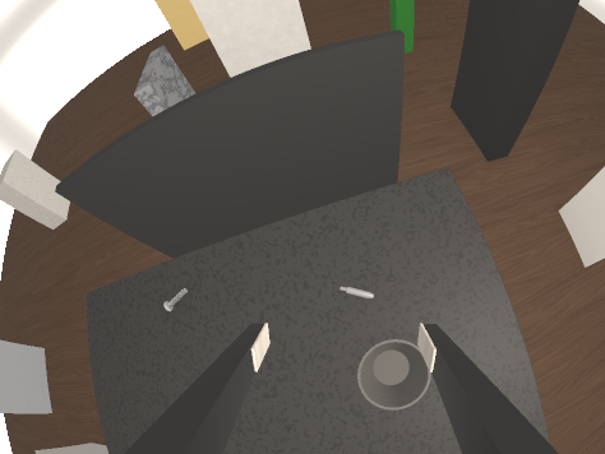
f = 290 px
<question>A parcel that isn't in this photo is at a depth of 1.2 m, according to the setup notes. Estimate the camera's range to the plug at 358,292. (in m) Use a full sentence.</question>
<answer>The z-distance from the camera to the plug at 358,292 is 0.399 m.</answer>
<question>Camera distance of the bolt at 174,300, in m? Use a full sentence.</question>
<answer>Relative to the camera, the bolt at 174,300 sits at a depth of 0.47 m.</answer>
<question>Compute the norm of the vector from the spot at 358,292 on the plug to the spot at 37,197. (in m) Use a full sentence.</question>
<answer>The 3D distance between the spot at 358,292 on the plug and the spot at 37,197 comes to 2.802 m.</answer>
